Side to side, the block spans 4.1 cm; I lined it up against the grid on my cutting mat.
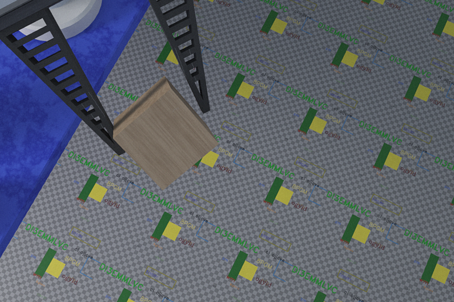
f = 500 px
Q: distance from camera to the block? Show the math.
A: Real size ≈ 4.1 cm (as stated)
Endpoints: (133, 159), (192, 108)
Size in pixels = √((192 − 133)² + (159 − 108)²) = 78 px
Depth = focal length × real size ÷ size in pixels = 500 × 4.1 ÷ 78 = 26.3 cm
